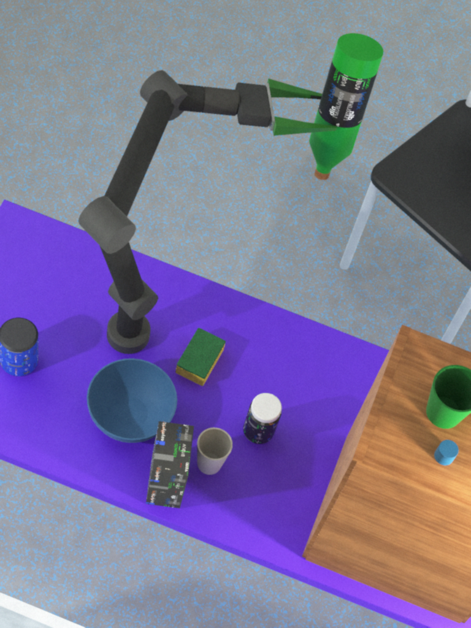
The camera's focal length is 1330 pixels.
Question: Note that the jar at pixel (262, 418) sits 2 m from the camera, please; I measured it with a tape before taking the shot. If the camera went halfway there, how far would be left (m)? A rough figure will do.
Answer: 1 m

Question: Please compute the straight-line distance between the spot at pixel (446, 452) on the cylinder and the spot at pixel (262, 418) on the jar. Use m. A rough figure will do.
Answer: 0.4 m

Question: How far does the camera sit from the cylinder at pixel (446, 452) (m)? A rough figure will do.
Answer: 1.7 m

